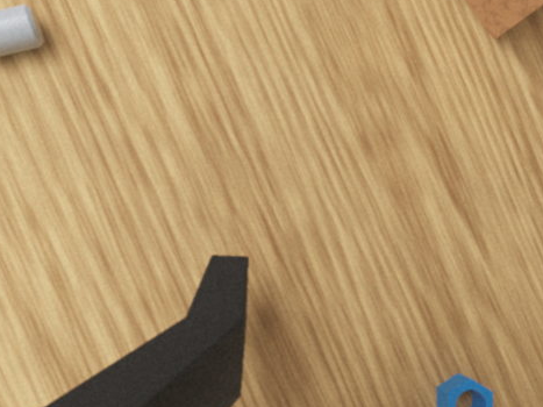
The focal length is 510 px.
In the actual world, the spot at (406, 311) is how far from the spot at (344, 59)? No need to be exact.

7 cm.

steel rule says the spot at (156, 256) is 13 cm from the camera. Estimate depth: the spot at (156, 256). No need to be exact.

13 cm.

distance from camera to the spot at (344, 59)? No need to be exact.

14 cm.

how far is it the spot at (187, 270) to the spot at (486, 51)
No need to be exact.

11 cm.

